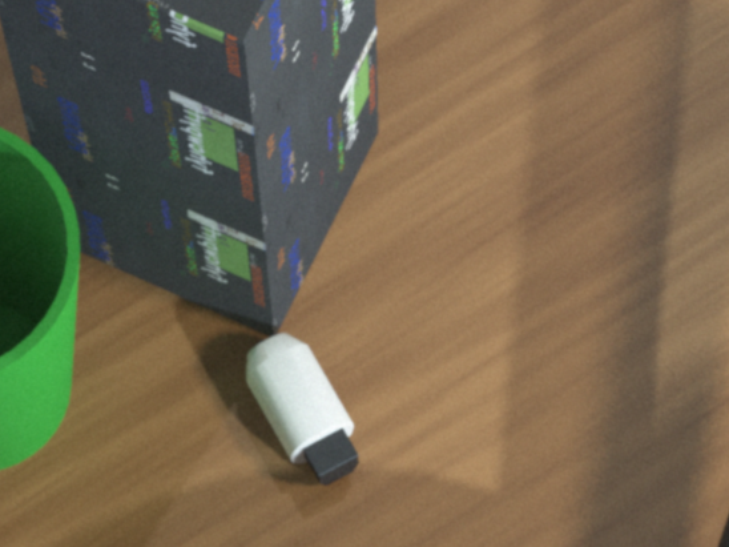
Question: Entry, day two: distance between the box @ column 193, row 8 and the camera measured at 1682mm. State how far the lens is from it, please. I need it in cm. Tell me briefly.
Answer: 168.2 cm from the camera.

